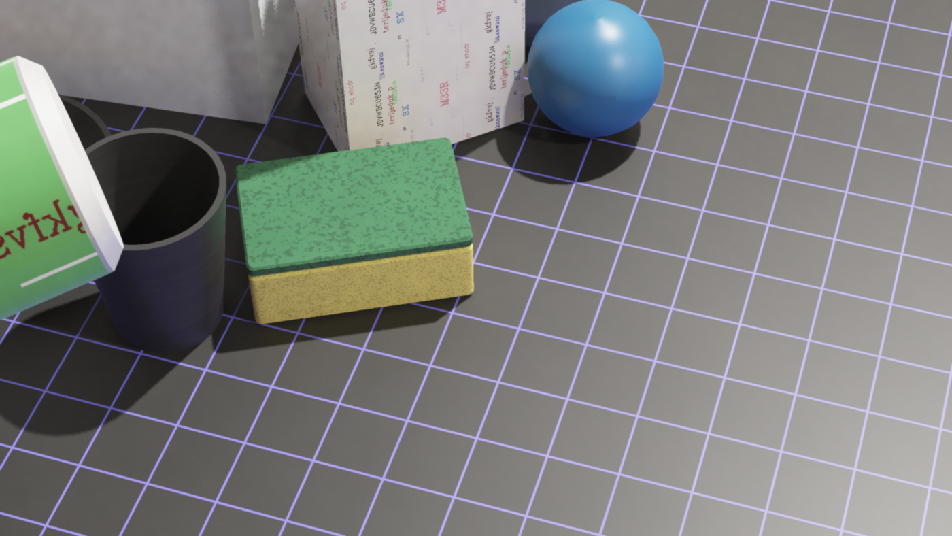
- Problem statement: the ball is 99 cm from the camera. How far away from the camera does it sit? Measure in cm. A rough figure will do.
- 99 cm
